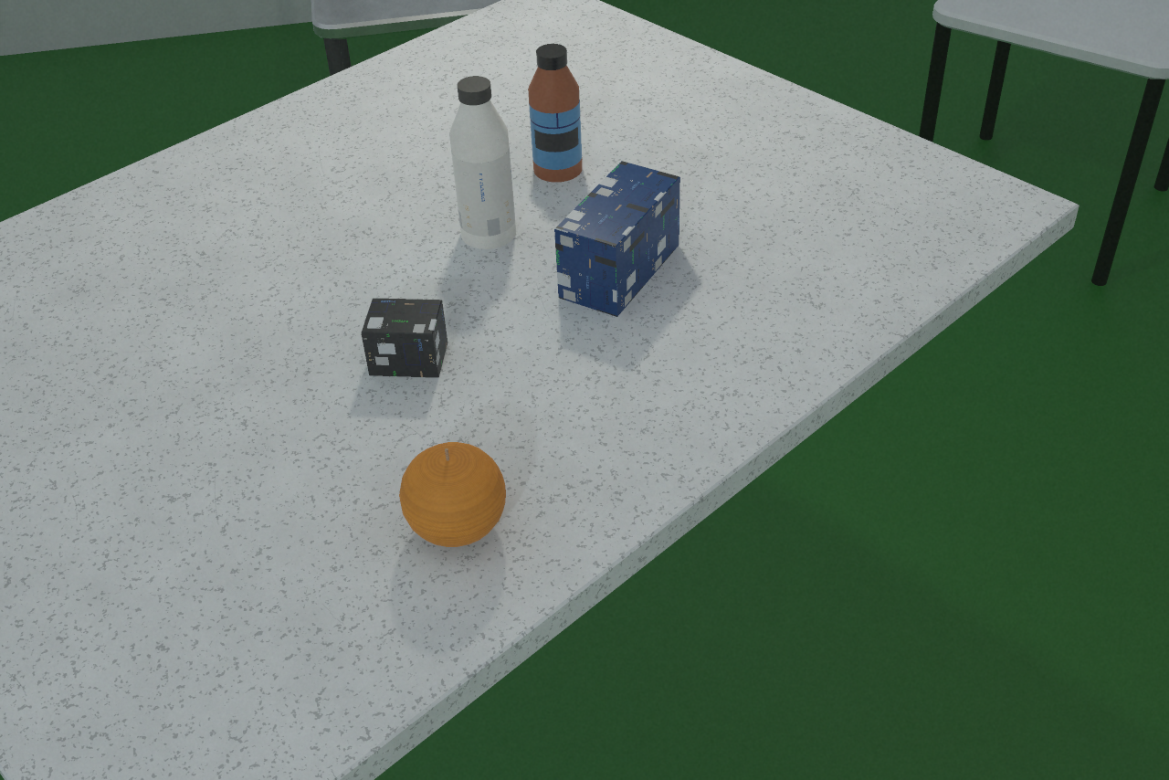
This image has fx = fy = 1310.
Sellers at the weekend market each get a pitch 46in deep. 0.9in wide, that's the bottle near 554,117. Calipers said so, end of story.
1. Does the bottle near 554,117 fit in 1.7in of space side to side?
yes
